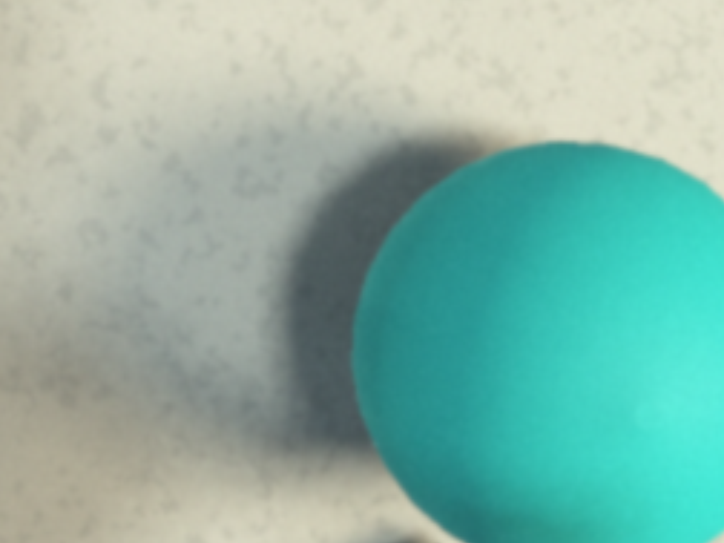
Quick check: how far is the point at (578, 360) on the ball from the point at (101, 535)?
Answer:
4.1 inches
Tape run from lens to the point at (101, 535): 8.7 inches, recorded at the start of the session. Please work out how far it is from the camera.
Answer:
8.7 inches
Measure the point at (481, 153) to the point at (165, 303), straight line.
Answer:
2.5 inches
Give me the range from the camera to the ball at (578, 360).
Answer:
6.2 inches
